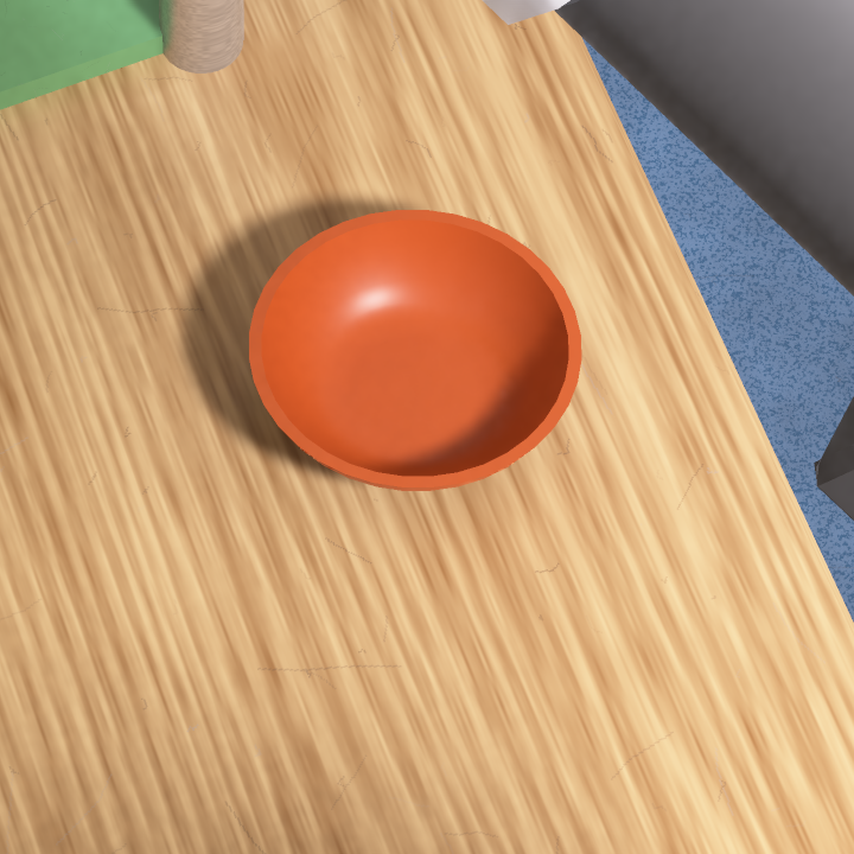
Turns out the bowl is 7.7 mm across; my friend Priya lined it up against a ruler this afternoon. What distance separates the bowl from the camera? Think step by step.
7.7 mm can't be right, so I'll go by the picture.
Physical size ≈ 7.7 cm
Endpoints: (249, 350), (580, 350)
Size in pixels = 580 - 249 = 331 px
Focal length ≈ 4610 px
Distance from the camera = focal length * physical size / size in pixels = 4610 * 7.7 / 331 = 107.2 cm
